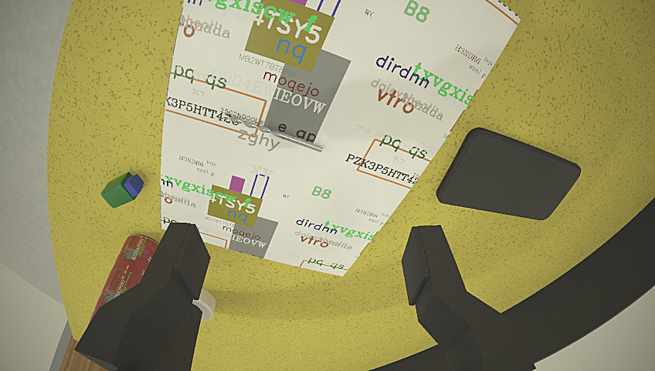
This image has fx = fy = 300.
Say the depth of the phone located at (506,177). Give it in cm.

The depth is 22.2 centimetres.

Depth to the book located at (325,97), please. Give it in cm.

Estimated at 15.2 centimetres.

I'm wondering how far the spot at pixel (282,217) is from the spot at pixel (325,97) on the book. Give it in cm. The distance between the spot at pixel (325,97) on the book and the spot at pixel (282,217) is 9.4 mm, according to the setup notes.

9.4 mm can't be right. It looks like about 9.4 centimetres.

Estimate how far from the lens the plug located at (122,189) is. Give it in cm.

21.1 centimetres.

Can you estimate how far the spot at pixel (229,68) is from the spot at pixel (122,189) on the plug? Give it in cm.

It's about 15.6 centimetres.

